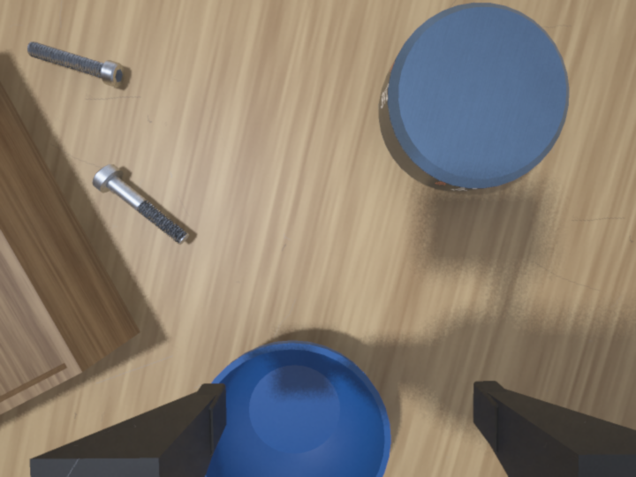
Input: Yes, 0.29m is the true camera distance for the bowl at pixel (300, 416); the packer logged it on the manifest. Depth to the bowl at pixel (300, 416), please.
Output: 0.29m
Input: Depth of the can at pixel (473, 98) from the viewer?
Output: 0.24m
